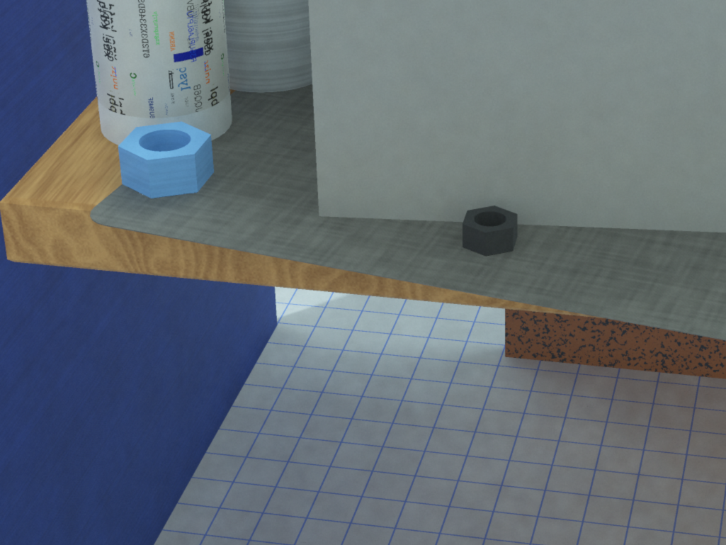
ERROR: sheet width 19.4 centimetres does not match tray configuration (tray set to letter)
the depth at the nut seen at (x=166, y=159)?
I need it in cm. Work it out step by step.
Actual size ≈ 3.6 cm
Edges: (120, 165), (212, 154)
Apparent size = √((212 − 120)² + (165 − 154)²) = 93 px
Focal length ≈ 1870 px
Depth = focal length × actual size ÷ apparent size = 1870 × 3.6 ÷ 93 = 72.4 cm
